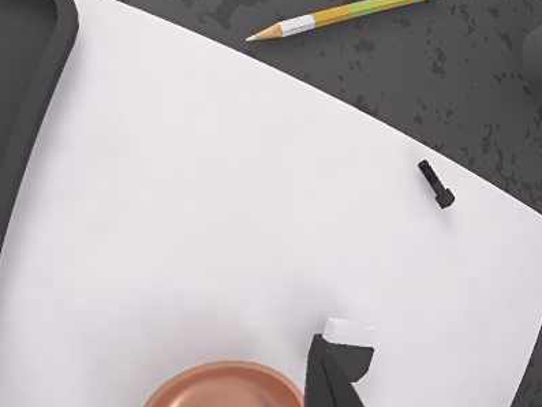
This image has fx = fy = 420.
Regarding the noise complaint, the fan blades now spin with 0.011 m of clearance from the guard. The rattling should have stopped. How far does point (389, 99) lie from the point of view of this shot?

Roughly 0.209 m

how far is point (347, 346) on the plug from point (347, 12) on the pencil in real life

Roughly 0.161 m

